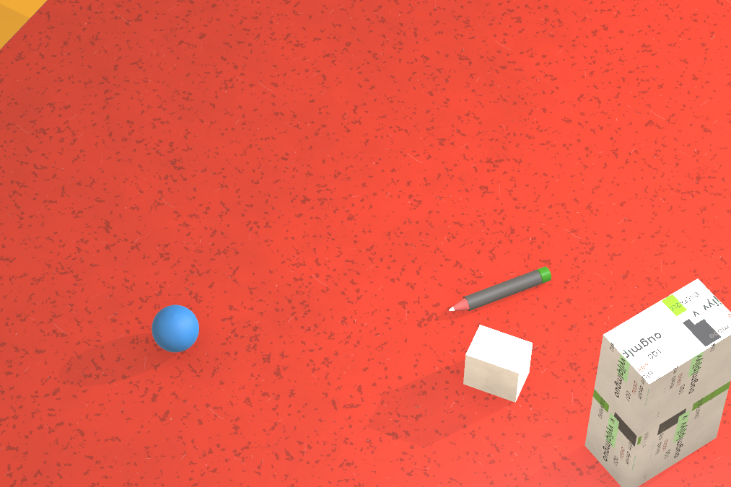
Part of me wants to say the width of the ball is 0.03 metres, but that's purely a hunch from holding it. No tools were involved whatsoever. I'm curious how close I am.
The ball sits 1.99 metres from the camera.
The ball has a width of 0.04 metres.
